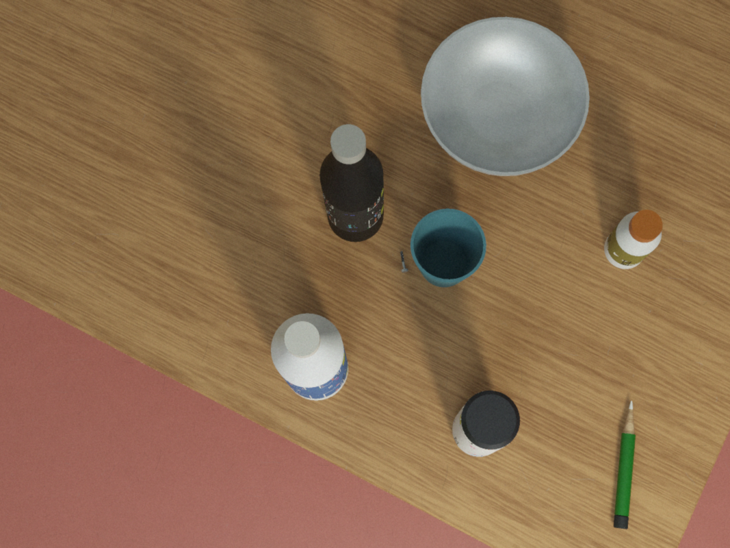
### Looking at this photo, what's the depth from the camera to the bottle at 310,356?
90.7 cm

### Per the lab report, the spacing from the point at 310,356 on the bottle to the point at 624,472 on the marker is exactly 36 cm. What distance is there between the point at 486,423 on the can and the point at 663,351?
25.4 cm

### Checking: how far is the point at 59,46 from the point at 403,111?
39 cm

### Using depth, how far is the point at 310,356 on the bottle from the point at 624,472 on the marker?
36 cm

